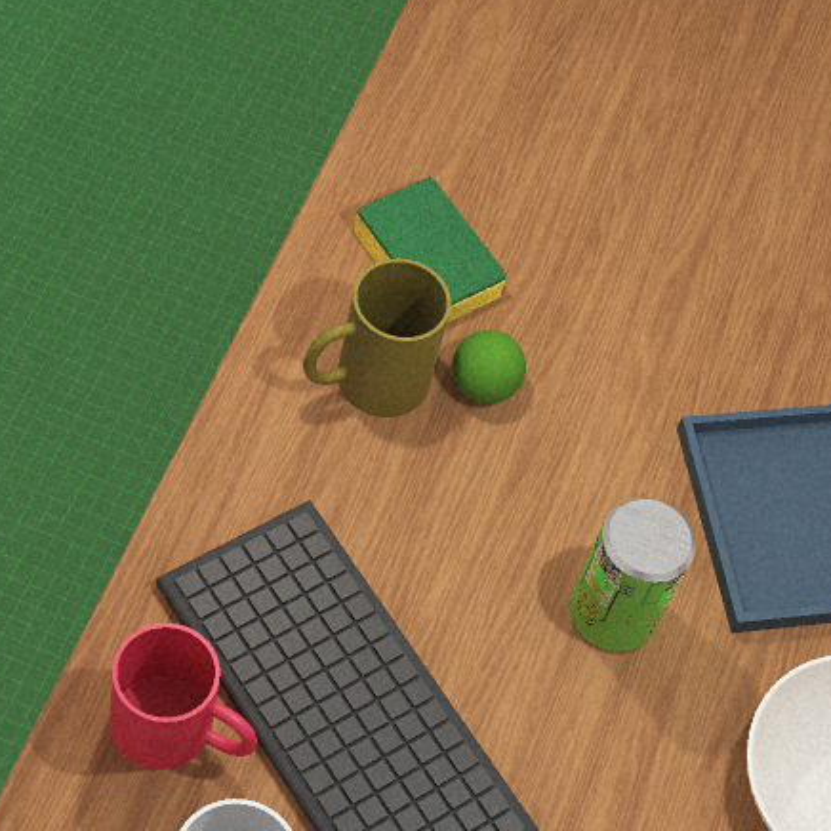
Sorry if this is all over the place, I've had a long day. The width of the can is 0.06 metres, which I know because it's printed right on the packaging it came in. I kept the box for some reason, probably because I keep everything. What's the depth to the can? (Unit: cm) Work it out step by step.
Actual size = 6.0 cm (from the question)
Endpoints: (589, 553), (672, 595)
Apparent size = √((672 − 589)² + (595 − 553)²) = 93 px
Focal length ≈ 2210 px
Depth = focal length × actual size ÷ apparent size = 2210 × 6.0 ÷ 93 = 142.6 cm
